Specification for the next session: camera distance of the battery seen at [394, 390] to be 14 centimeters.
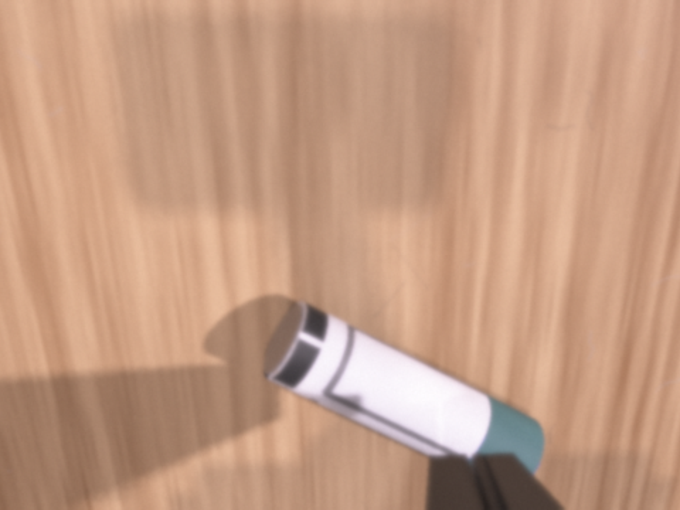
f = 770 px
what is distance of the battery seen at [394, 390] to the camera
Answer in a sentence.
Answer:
Along the camera's viewing axis, the battery seen at [394, 390] is 12.7 centimeters out.
